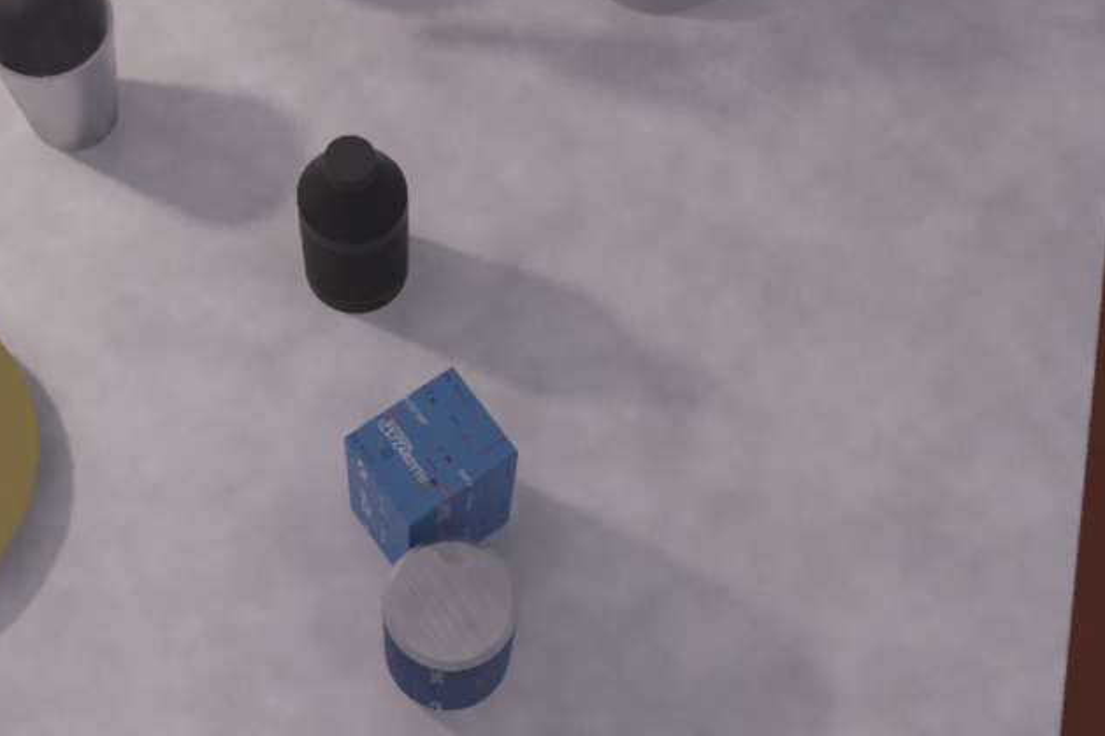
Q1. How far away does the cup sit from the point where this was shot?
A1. Approximately 125.6 centimetres

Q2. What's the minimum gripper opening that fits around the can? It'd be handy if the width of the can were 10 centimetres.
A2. Approximately 7 centimetres

